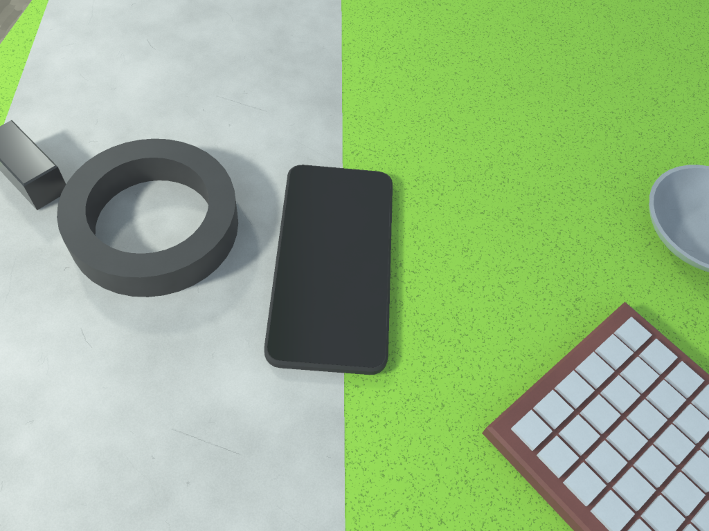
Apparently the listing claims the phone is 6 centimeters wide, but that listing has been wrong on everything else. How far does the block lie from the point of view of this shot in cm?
Looks like 42.2 centimeters.
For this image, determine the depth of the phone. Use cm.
The phone sits about 41.9 centimeters away.
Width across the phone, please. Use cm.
7.3 centimeters wide.
